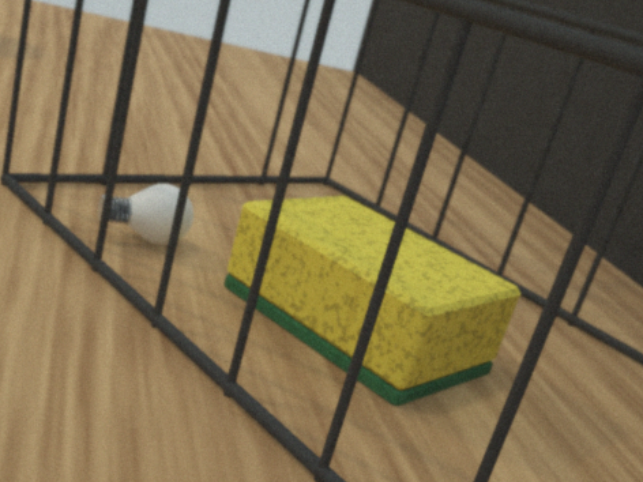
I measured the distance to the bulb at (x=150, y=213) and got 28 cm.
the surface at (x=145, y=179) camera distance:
34.4 cm
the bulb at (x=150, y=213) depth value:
28 cm
